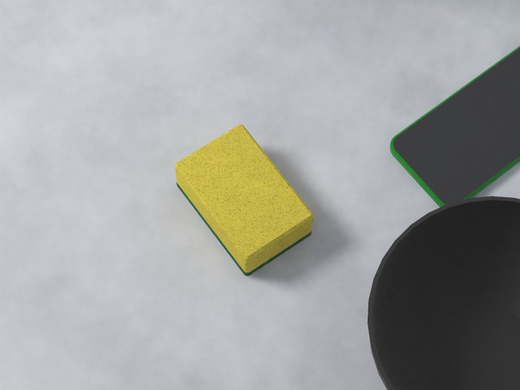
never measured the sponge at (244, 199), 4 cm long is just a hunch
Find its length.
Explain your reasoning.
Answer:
Depth ≈ 105.1 cm
Edges: (204, 146), (284, 252)
Size in the image = sqrt((284 - 204)^2 + (252 - 146)^2) = 133 px
Focal length ≈ 1410 px
Real size = depth * size in the image / focal length = 105.1 * 133 / 1410 = 9.9 cm
